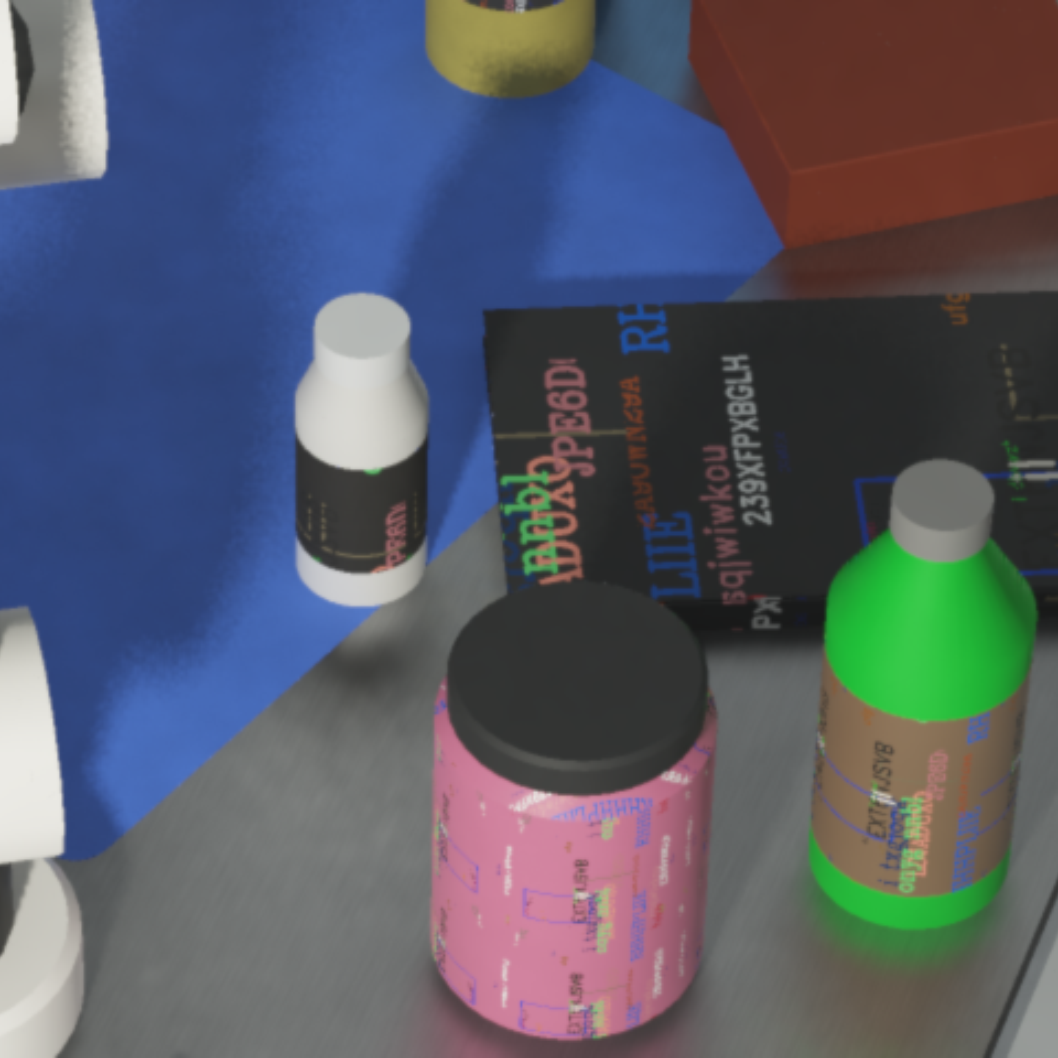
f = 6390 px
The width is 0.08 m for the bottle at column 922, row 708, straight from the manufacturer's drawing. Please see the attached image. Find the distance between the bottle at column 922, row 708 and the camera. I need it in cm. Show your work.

Real span = 8.0 cm (as stated)
Endpoints: (820, 685), (1027, 703)
Apparent span = √((1027 − 820)² + (703 − 685)²) = 208 px
Distance from the camera = focal length × real span ÷ apparent span = 6390 × 8.0 ÷ 208 = 245.8 cm
